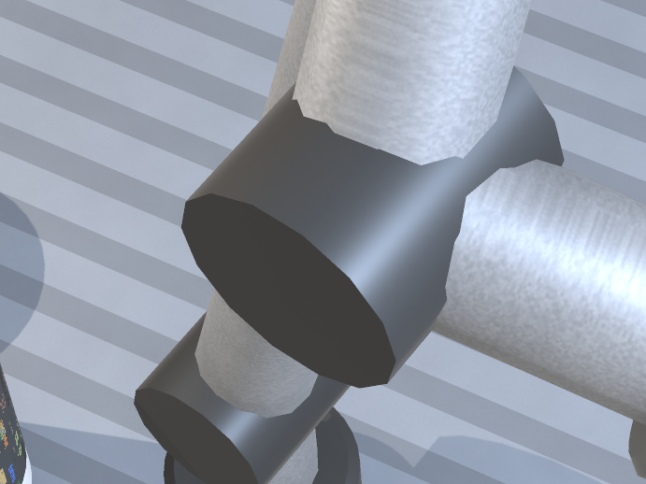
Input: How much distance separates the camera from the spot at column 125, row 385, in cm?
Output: About 99.6 centimetres
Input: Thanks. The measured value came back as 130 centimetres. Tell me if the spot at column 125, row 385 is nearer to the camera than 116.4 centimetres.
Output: No
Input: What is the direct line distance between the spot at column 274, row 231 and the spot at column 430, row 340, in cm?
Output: About 65.7 centimetres
